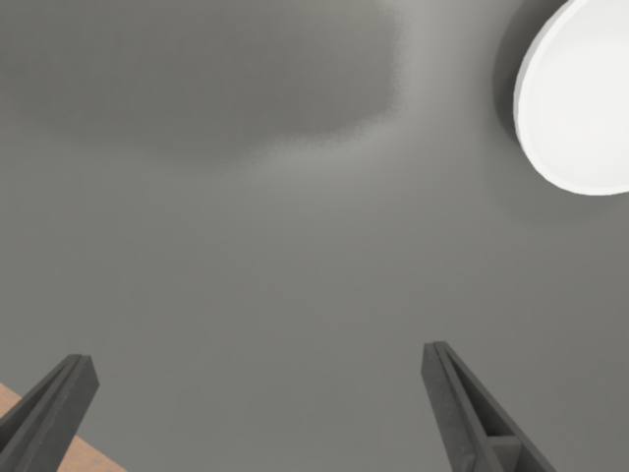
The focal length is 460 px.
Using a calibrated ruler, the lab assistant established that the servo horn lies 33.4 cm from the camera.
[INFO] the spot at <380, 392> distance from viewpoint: 29.2 cm
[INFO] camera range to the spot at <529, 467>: 7 cm
